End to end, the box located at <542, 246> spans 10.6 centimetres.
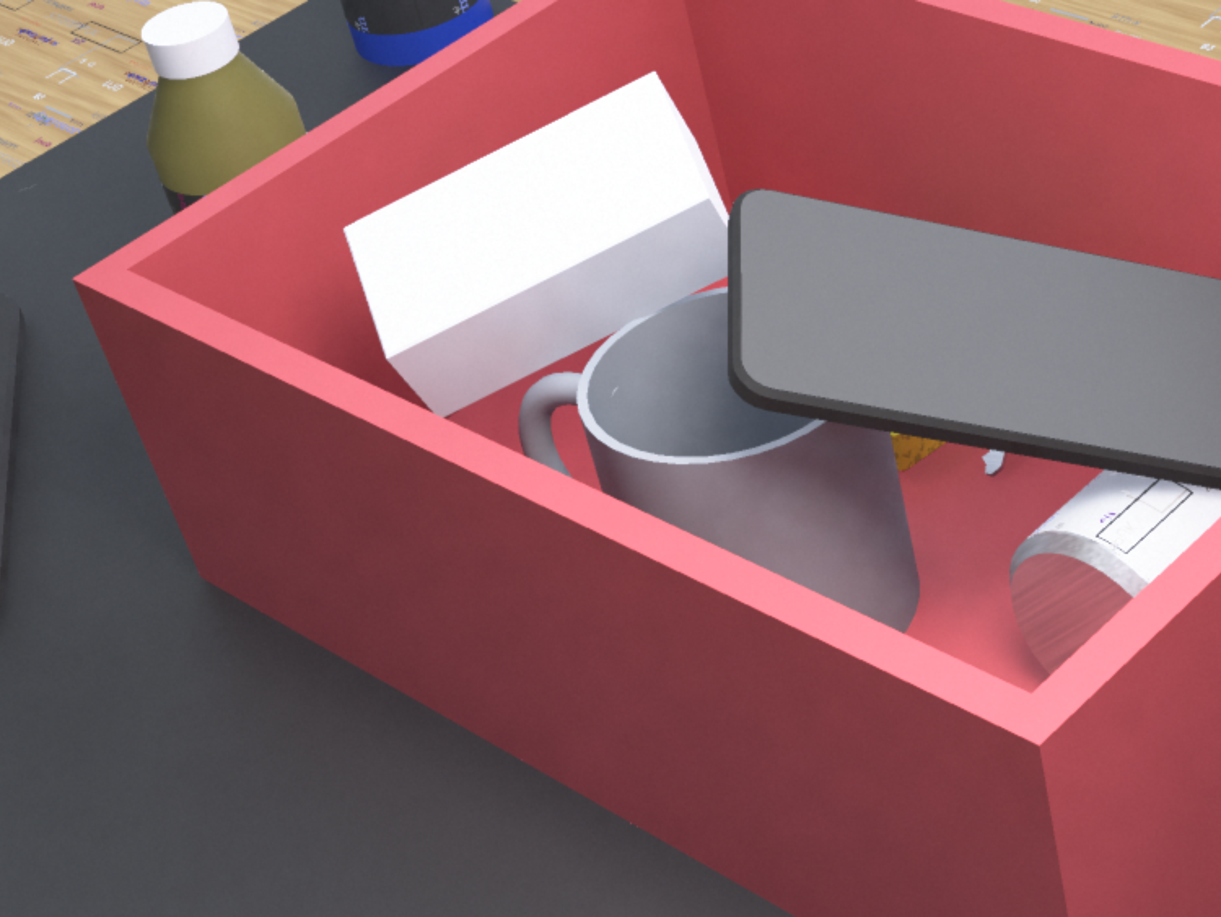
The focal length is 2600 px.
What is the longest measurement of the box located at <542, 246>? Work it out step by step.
Actual size ≈ 10.6 cm (from the question)
So the length is 10.6 cm.
